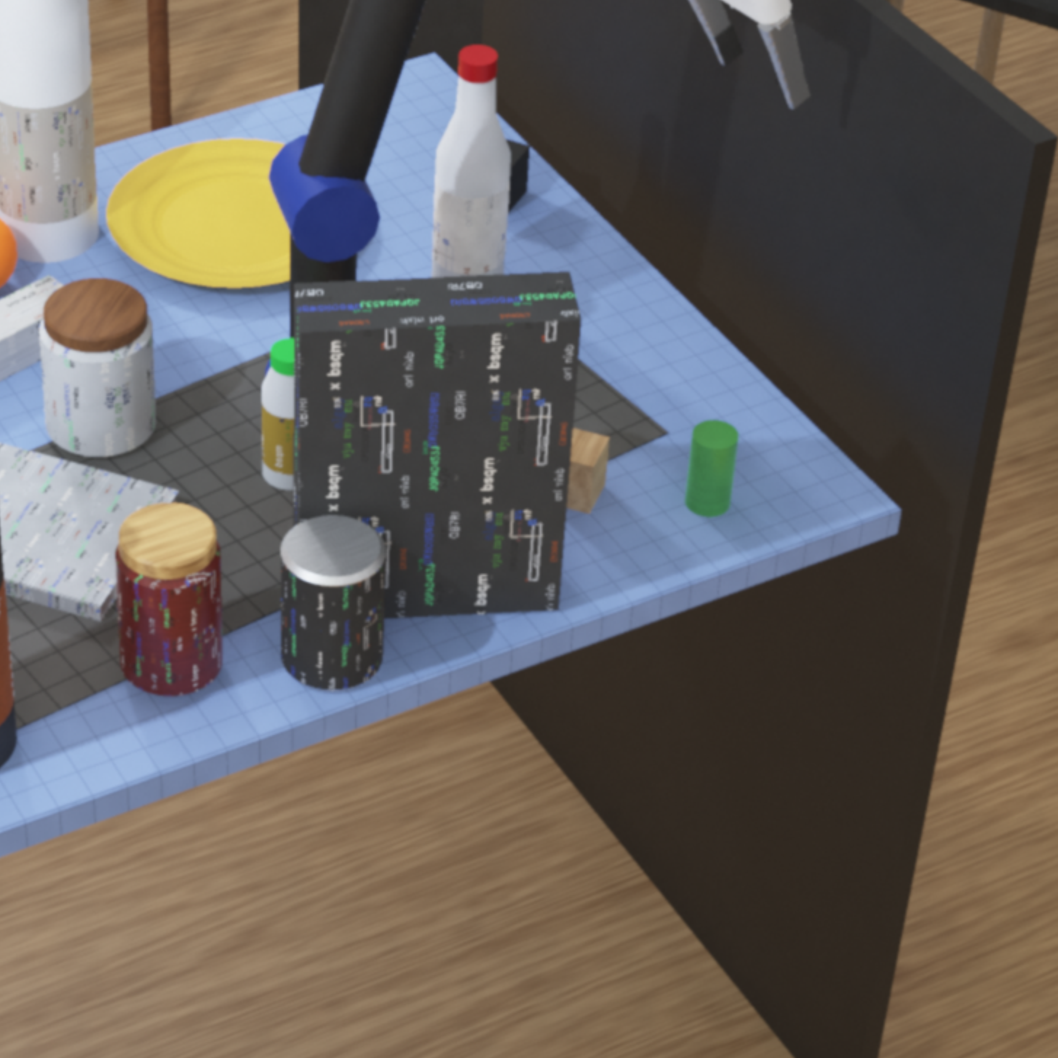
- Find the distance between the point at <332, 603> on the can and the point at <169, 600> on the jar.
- 0.11 meters
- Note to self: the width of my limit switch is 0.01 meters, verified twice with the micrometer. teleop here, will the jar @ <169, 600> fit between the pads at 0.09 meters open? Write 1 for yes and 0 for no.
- 1
